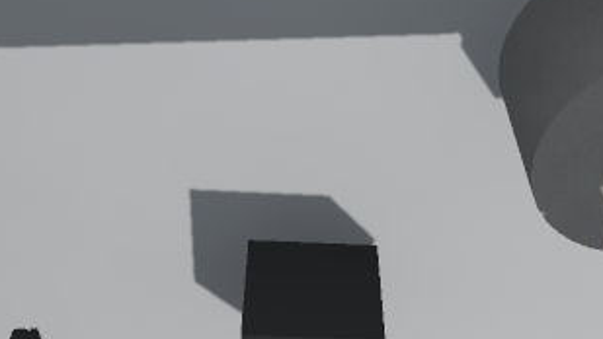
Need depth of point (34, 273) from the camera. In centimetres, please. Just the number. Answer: 19.4
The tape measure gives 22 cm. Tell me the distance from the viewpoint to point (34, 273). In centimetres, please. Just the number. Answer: 22
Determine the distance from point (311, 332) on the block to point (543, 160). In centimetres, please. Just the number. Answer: 7.1
